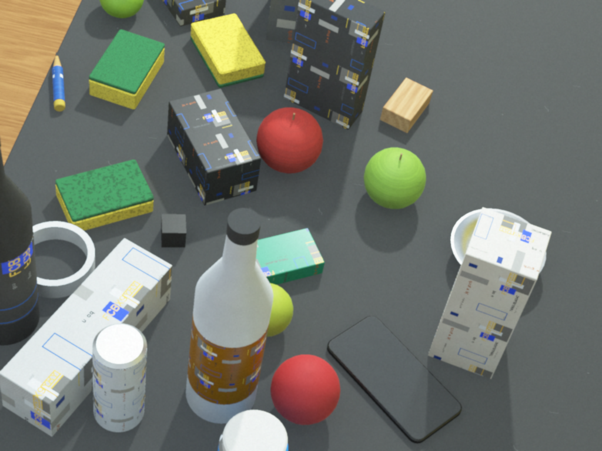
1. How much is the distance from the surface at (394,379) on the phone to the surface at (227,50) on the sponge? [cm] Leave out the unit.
51.9
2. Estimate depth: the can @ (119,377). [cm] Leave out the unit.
120.4
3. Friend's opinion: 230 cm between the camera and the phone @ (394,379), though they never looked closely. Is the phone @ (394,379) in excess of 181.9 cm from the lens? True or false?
false
